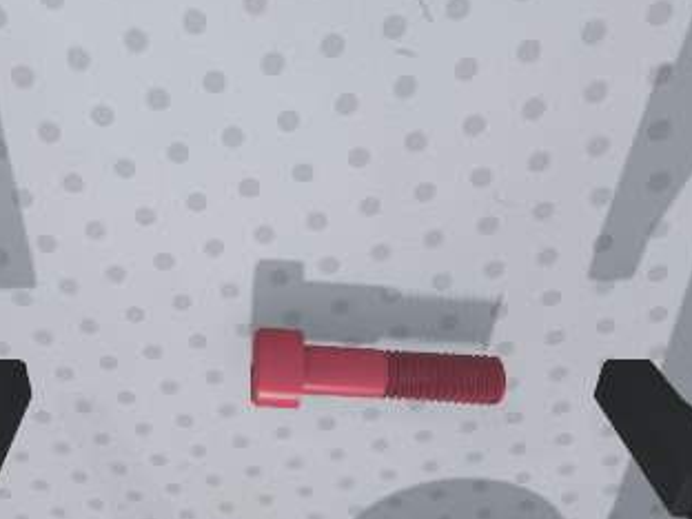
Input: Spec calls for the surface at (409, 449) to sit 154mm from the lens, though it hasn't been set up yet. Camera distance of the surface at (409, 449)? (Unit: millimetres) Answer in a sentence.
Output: The range from the camera to the surface at (409, 449) is 162mm.
